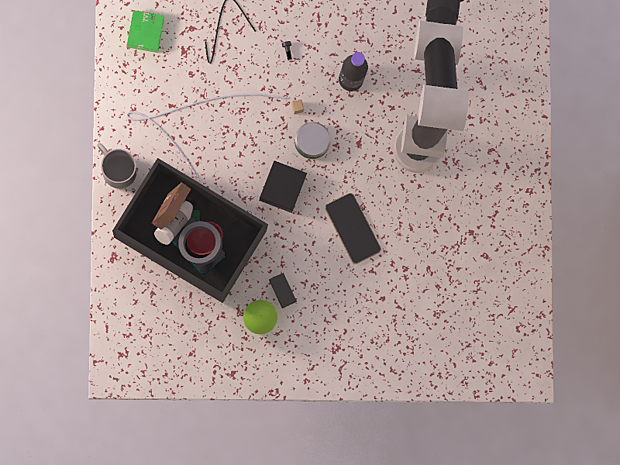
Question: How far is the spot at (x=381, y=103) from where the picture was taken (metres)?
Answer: 5.37 m

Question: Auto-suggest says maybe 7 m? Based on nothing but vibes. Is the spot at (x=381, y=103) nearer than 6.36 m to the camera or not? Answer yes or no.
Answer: yes

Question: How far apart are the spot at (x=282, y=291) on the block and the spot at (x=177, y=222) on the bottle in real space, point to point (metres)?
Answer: 0.3 m

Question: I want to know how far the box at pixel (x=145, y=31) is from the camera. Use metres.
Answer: 5.33 m

